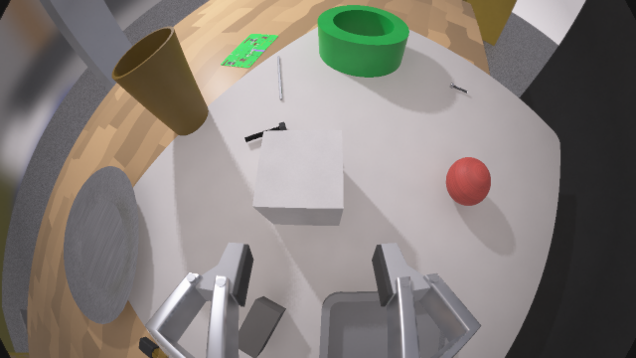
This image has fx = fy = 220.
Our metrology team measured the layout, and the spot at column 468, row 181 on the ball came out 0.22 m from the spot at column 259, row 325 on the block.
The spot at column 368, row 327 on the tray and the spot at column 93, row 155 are 0.511 m apart.
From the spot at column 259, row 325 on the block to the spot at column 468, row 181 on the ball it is 0.22 m.
